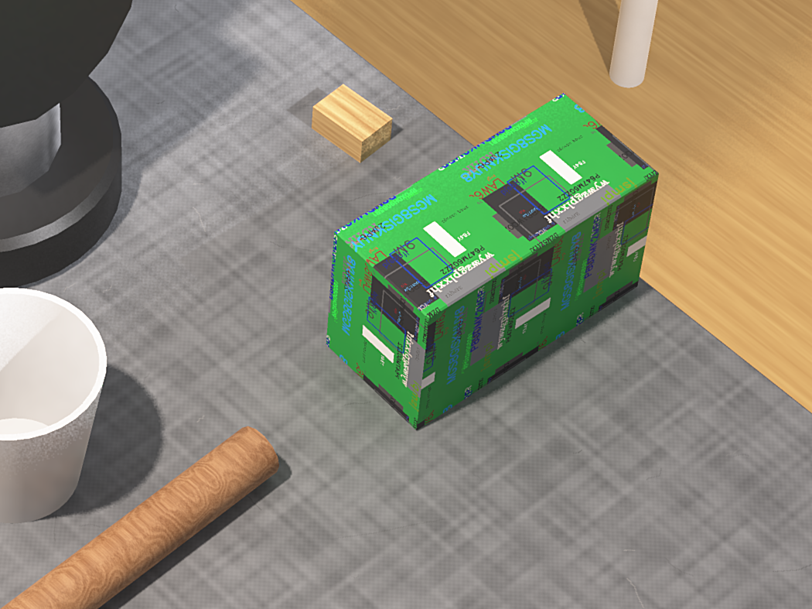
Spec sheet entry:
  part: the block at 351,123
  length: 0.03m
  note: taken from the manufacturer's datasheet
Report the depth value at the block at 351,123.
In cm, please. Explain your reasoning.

Physical size ≈ 3.0 cm (from the question)
Endpoints: (321, 101), (382, 145)
Size in pixels = √((382 − 321)² + (145 − 101)²) = 75 px
Focal length ≈ 3070 px
Depth = focal length × physical size / size in pixels = 3070 × 3.0 / 75 = 122.8 cm
